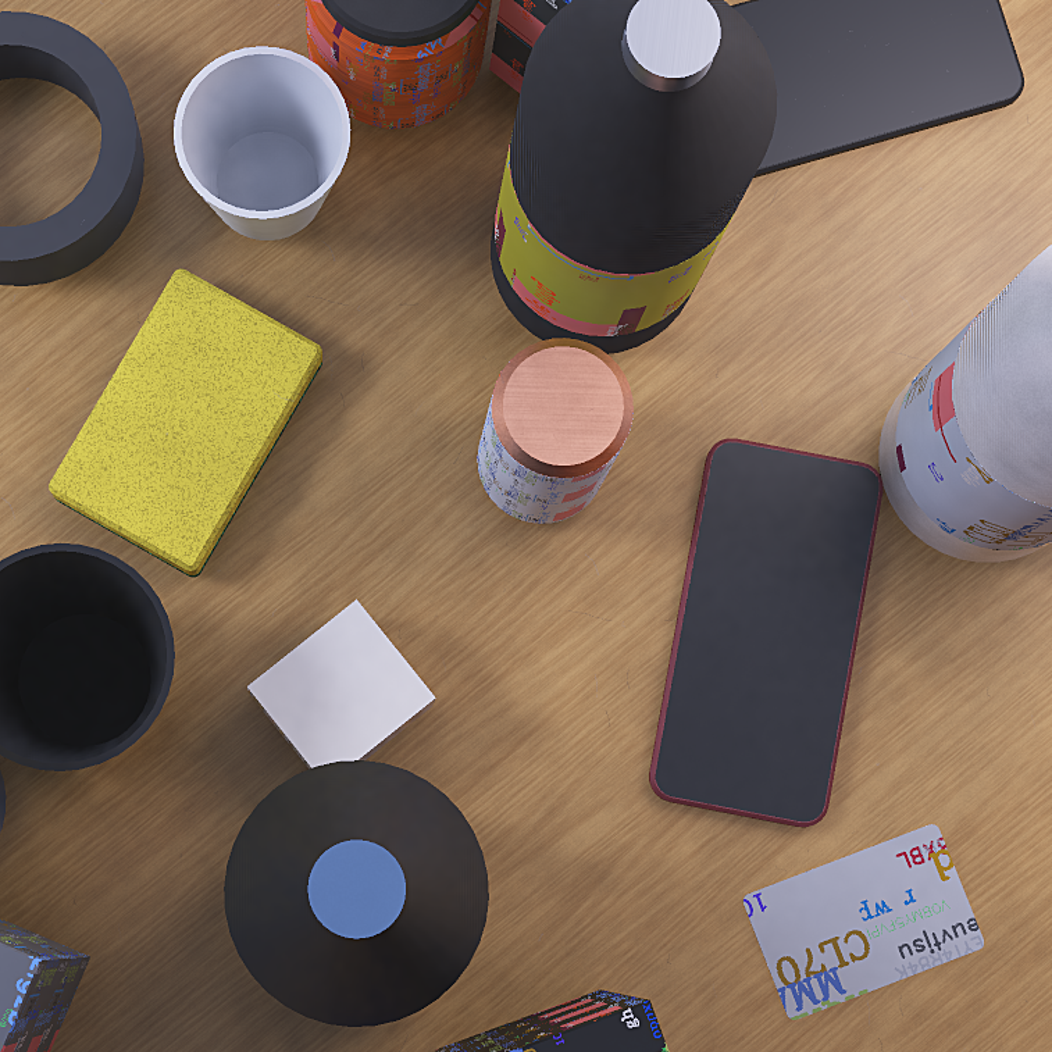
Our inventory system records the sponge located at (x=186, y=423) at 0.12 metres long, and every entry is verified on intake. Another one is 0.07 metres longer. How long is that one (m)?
0.19 metres
